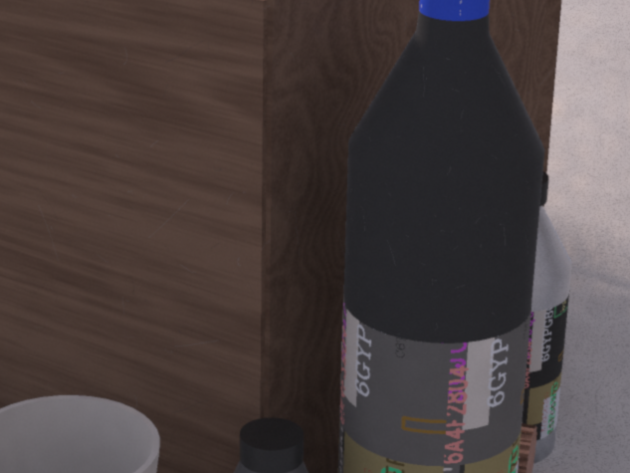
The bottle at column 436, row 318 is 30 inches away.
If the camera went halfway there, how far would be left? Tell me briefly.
Going by the figure you gave, it's 15 inches.
